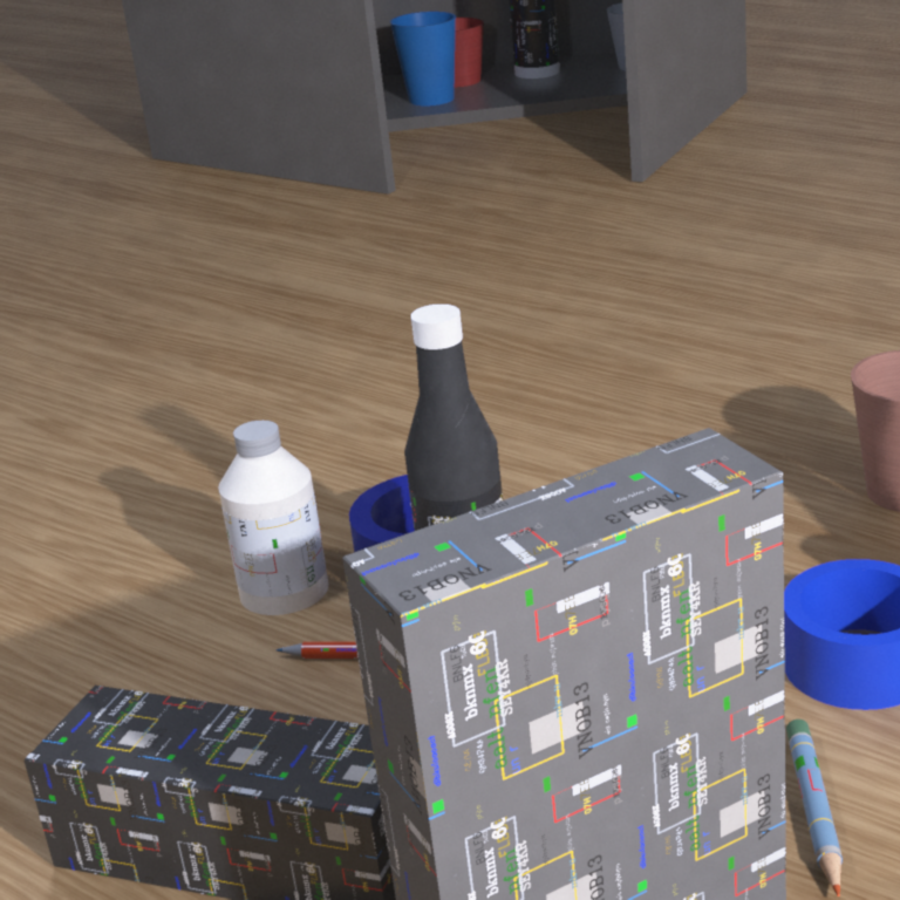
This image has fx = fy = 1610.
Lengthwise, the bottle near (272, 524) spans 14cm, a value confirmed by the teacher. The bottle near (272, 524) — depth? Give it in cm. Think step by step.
Real size = 14.0 cm, as given
Edges: (254, 421), (286, 613)
Apparent size = sqrt((286 - 254)**2 + (613 - 421)**2) = 195 px
Depth = focal length * real size / apparent size = 1610 * 14.0 / 195 = 115.6 cm
